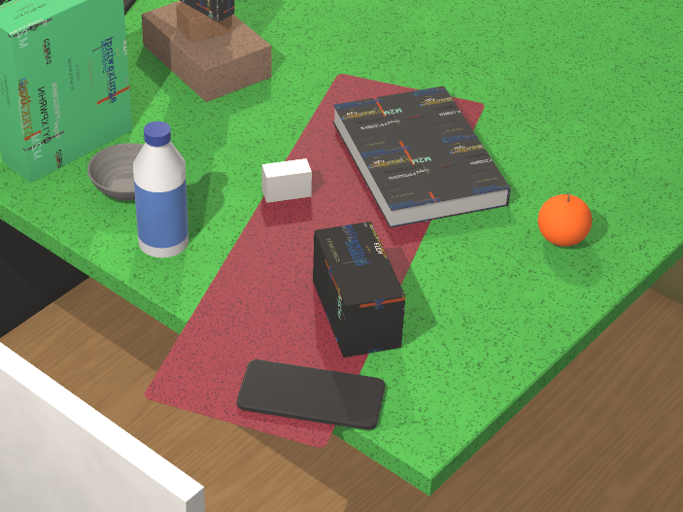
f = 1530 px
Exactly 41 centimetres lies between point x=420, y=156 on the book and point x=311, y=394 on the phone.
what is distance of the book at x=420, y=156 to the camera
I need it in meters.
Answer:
about 1.89 meters
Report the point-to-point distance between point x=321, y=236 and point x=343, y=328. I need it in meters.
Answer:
about 0.12 meters
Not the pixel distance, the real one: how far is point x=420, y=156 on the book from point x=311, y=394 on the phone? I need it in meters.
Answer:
0.41 meters
